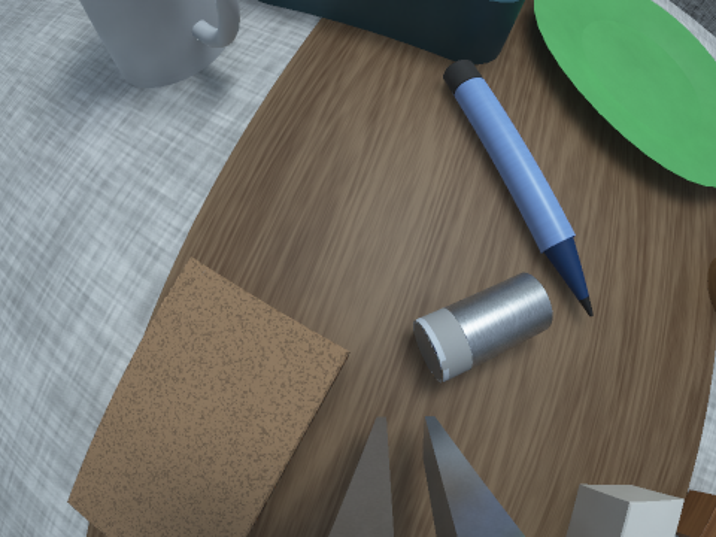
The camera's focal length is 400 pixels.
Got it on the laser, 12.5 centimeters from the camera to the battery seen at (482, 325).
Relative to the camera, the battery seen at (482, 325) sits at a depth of 12.5 centimeters.
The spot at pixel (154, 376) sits 11.3 centimeters from the camera.
